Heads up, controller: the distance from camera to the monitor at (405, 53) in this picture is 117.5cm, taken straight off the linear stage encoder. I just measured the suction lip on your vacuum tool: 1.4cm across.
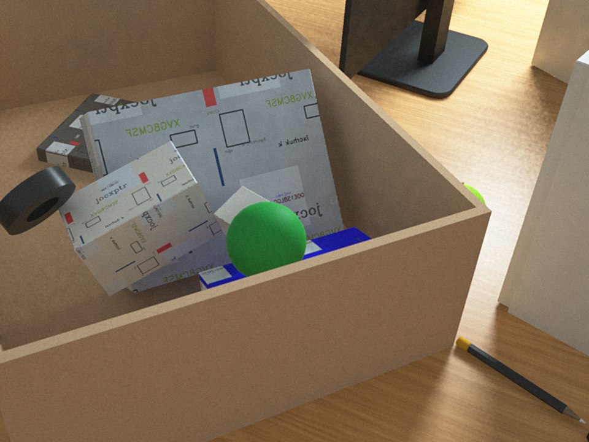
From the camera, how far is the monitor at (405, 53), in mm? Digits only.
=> 1175
